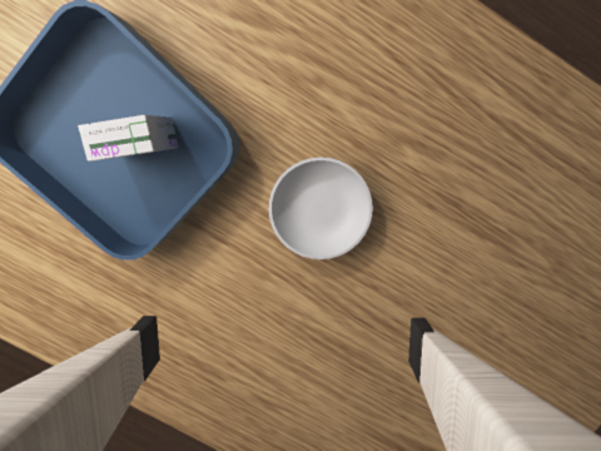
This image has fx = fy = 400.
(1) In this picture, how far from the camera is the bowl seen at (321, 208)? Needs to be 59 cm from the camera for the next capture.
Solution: ~46.7 cm
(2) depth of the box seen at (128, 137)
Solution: ~38.2 cm
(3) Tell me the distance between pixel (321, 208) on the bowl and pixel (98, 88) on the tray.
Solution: ~28 cm
